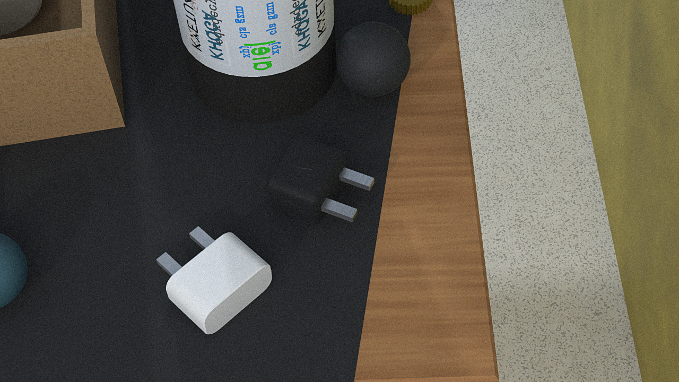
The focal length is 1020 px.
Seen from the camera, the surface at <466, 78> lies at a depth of 1517 mm.
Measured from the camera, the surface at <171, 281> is 504 mm away.
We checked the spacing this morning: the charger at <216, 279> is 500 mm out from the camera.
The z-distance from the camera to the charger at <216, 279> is 500 mm.
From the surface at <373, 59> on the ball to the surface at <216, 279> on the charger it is 153 mm.
